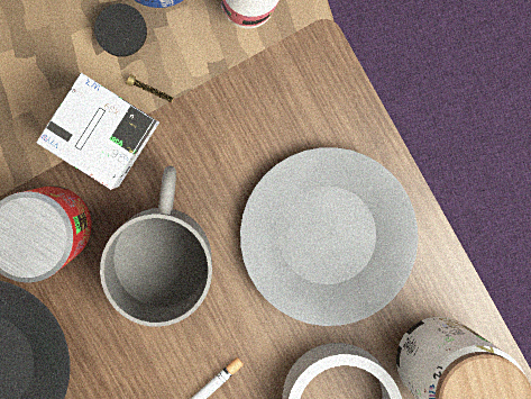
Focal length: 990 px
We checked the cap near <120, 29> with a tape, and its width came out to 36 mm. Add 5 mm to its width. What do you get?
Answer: 41 mm
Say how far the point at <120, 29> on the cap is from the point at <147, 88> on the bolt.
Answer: 43 mm
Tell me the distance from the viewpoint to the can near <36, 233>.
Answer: 575 mm
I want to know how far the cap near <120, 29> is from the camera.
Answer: 662 mm
